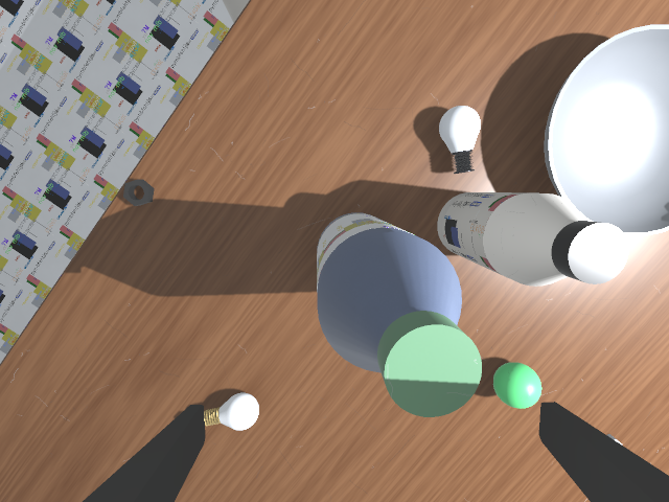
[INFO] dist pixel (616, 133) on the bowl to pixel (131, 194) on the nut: 16 inches
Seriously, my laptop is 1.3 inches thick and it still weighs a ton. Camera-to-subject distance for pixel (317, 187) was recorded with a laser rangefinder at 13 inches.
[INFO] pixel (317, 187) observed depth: 13 inches
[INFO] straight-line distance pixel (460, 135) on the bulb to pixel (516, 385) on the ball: 9 inches
